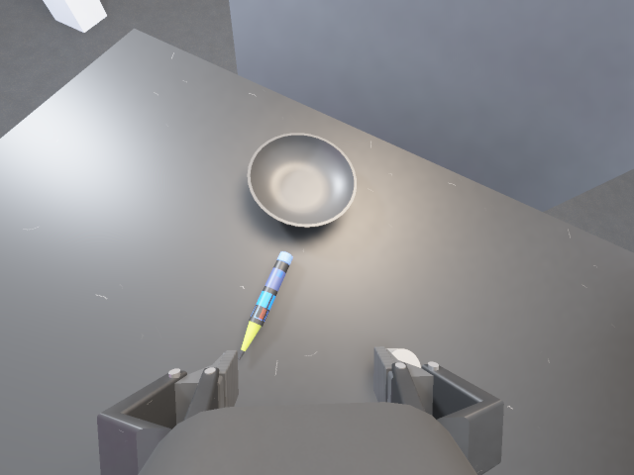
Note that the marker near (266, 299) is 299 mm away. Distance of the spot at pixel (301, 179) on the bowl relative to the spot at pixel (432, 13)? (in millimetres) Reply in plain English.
I get 445 mm.

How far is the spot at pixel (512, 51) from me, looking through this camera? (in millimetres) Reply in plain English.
Depth: 517 mm.

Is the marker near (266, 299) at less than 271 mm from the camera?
nope

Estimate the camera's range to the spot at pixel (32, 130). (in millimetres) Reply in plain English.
343 mm from the camera.

